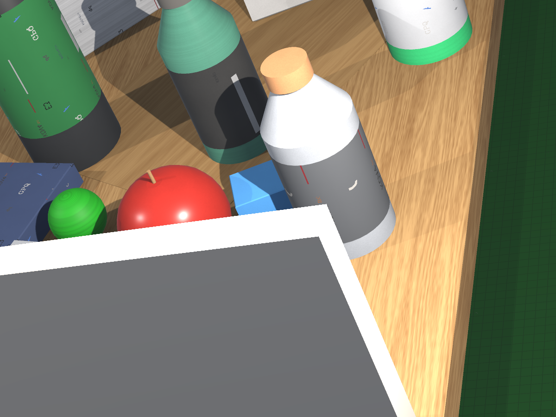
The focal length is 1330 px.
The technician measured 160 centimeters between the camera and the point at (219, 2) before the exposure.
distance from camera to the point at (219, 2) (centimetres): 160
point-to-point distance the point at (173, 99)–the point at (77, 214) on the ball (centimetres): 23.8
